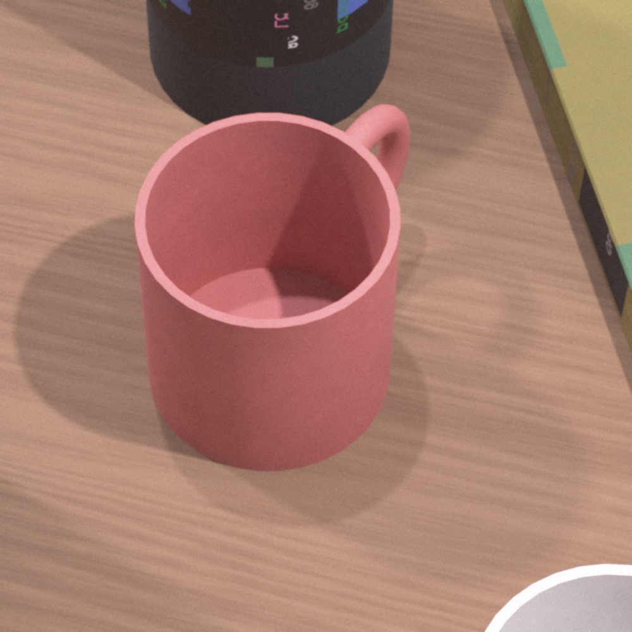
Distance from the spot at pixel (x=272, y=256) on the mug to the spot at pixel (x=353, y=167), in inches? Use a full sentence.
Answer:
The 3D distance between the spot at pixel (x=272, y=256) on the mug and the spot at pixel (x=353, y=167) comes to 2.8 inches.
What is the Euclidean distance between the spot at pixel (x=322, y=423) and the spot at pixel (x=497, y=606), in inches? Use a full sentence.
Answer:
The Euclidean distance from the spot at pixel (x=322, y=423) to the spot at pixel (x=497, y=606) measures 3.1 inches.
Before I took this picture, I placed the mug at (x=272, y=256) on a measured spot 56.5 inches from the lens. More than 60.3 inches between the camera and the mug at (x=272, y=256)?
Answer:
no
